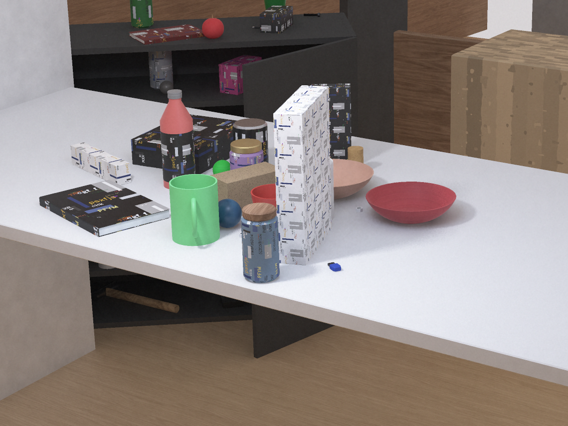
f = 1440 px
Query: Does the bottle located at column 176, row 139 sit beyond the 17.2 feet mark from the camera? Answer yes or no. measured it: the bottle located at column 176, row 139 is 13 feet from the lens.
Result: No
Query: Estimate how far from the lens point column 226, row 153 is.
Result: Around 13.9 feet
